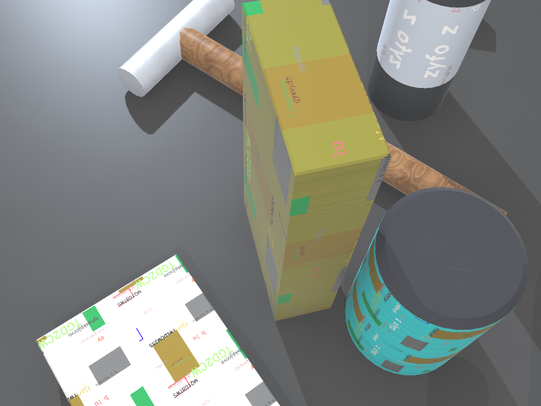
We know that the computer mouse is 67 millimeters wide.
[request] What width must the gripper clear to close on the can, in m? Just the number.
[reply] 0.073
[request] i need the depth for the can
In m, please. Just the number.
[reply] 0.279
